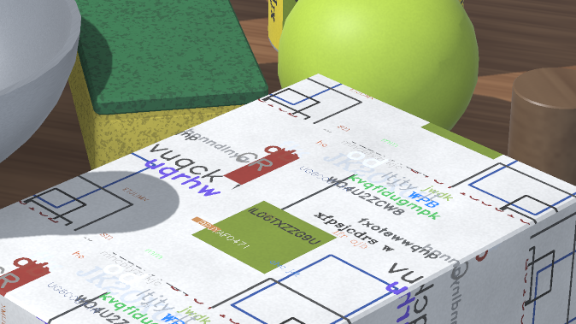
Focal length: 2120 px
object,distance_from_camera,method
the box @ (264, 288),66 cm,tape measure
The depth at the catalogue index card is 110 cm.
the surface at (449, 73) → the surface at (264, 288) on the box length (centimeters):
24.2
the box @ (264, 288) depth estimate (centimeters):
66
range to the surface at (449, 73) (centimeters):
87.7
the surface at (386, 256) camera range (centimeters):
67.9
